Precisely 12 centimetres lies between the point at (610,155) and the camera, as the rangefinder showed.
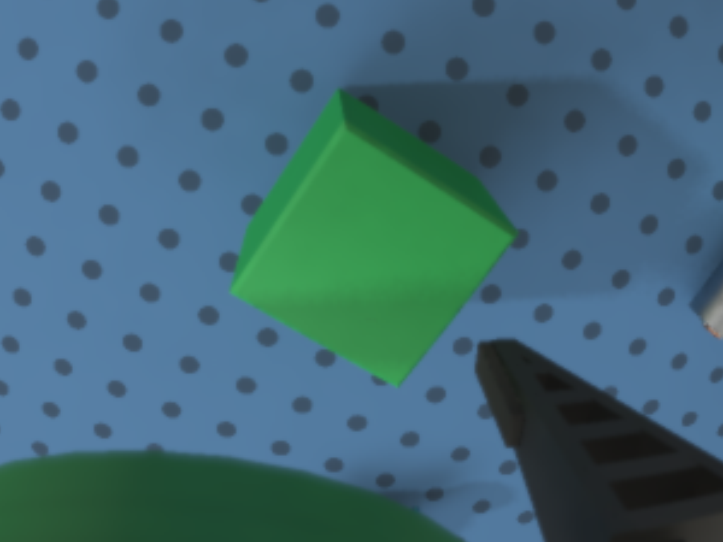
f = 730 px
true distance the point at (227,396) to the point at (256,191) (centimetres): 4
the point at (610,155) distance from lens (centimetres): 12
